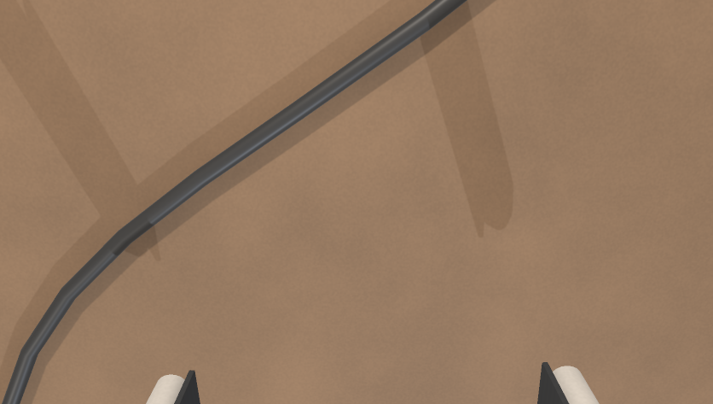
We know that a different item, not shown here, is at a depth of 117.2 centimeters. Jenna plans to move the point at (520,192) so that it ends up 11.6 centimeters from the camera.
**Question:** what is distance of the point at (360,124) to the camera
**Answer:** 12.9 centimeters

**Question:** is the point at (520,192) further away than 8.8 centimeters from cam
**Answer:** yes

